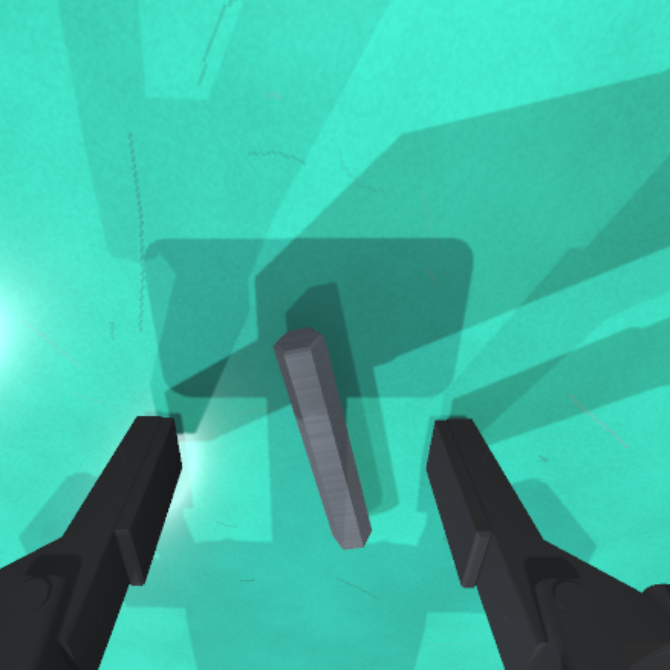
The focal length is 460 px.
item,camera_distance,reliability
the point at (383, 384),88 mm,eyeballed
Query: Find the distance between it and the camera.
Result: ~90 mm
